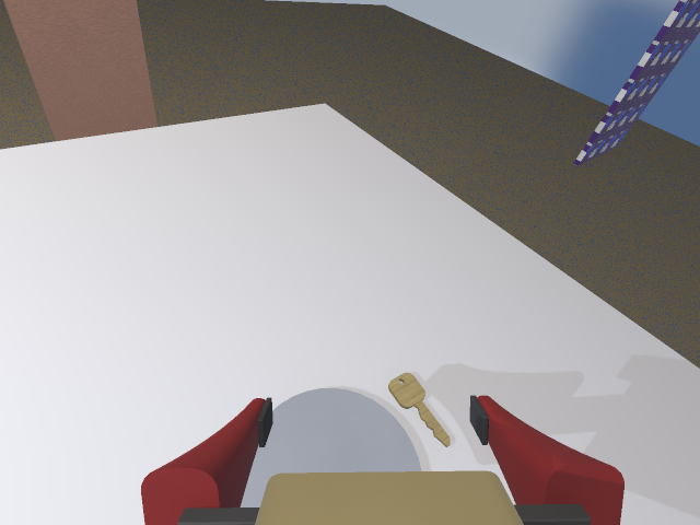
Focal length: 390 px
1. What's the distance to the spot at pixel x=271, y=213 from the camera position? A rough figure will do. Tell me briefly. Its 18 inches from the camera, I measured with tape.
The answer is 18 inches.
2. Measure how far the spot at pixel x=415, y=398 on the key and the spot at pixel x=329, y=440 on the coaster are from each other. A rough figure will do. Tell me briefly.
It comes to 3 inches.
